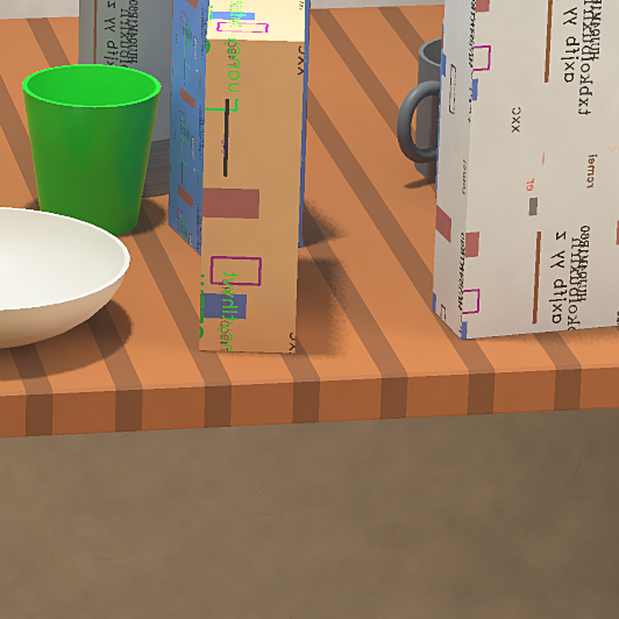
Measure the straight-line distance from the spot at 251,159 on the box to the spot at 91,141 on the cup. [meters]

0.22 metres

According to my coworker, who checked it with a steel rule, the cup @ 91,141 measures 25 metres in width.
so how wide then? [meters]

25 metres can't be right. It looks like about 0.08 metres.

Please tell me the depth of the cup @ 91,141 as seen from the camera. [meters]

2.93 metres

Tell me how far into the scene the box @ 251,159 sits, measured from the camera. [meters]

2.73 metres

